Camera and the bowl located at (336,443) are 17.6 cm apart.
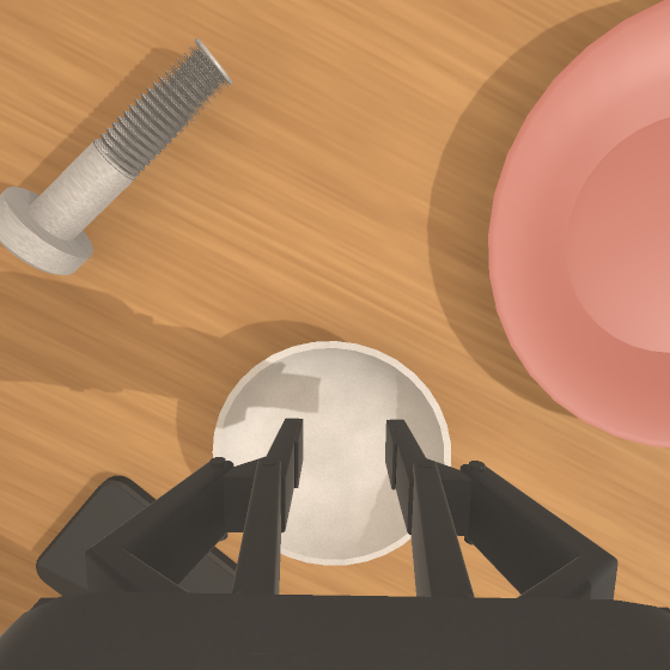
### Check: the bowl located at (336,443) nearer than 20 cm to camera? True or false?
true

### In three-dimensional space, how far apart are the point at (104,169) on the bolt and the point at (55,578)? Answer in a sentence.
In the real scene, the point at (104,169) on the bolt and the point at (55,578) are separated by 16.9 cm, point to point.

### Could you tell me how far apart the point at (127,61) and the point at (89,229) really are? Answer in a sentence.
As the crow flies, the point at (127,61) to the point at (89,229) is 6.2 cm.

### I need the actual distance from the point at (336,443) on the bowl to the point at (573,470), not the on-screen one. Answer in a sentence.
A straight line from the point at (336,443) on the bowl to the point at (573,470) would be 9.6 cm long.

